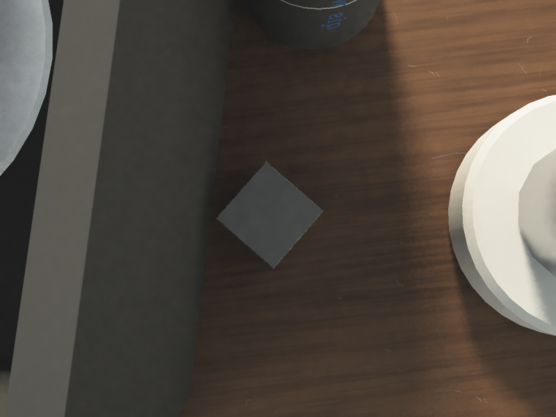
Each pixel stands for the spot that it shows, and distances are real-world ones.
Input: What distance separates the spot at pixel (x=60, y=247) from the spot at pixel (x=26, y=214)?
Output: 0.238 m
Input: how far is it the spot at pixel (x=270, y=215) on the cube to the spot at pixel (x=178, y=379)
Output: 0.09 m
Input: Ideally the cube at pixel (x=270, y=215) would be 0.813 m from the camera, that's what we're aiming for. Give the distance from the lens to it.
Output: 0.317 m
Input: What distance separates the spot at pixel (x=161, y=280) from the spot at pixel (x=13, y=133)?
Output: 0.11 m
